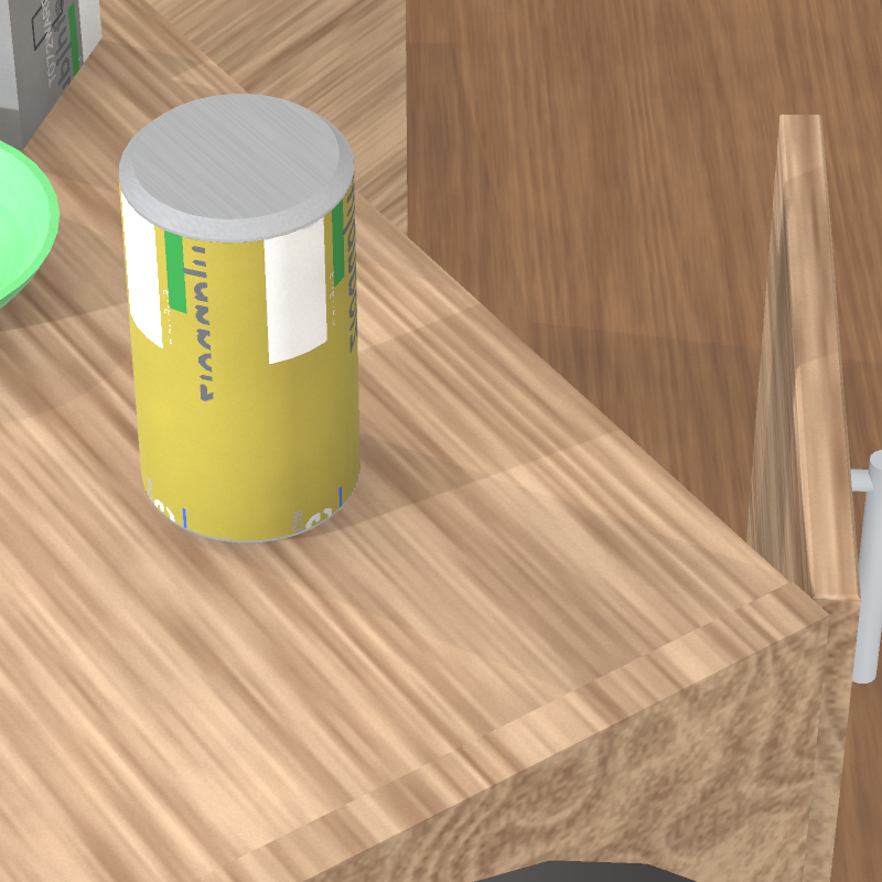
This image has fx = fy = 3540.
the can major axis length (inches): 5.2
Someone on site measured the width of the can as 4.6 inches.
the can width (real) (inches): 4.6
